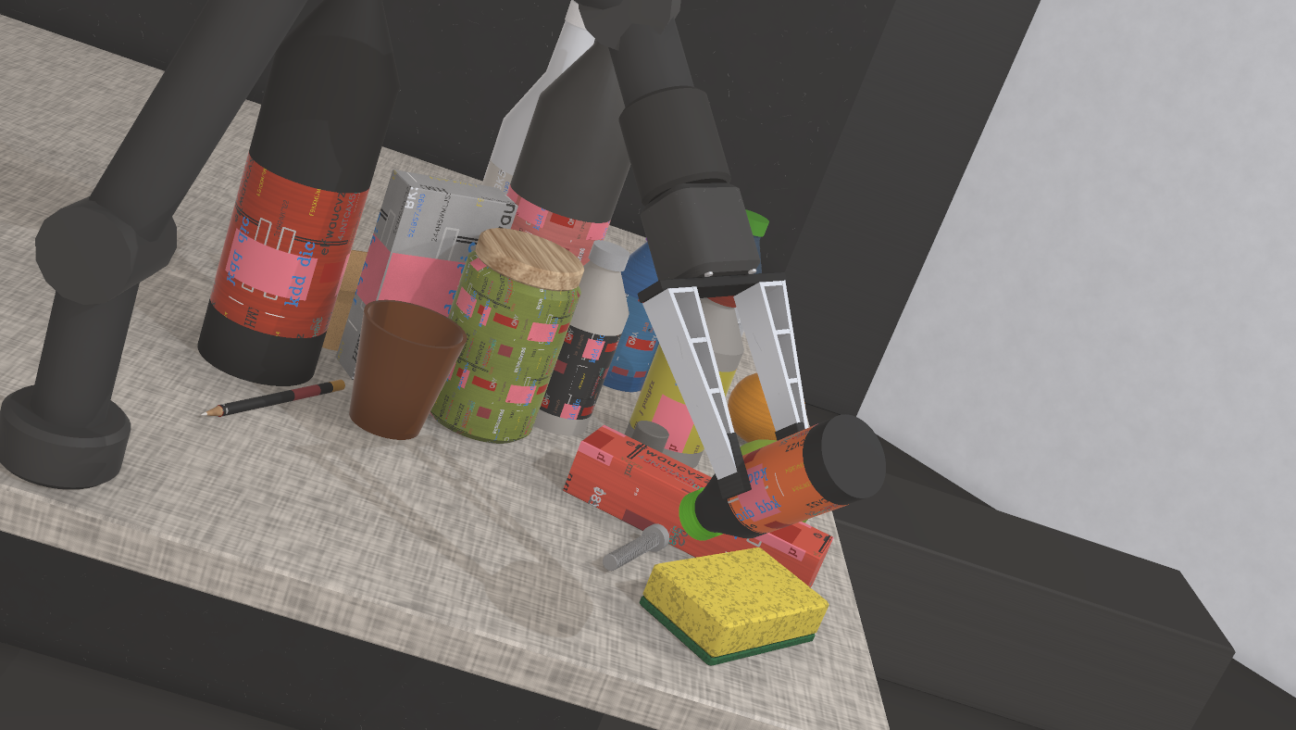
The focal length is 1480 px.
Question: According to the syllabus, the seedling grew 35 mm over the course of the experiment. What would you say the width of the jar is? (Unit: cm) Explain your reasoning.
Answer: Distance from the camera ~ 110.2 cm
Edges: (452, 320), (558, 355)
Size in the image = sqrt((558 - 452)**2 + (355 - 320)**2) = 112 px
True size = distance from the camera * size in the image / focal length = 110.2 * 112 / 1480 = 8.3 cm
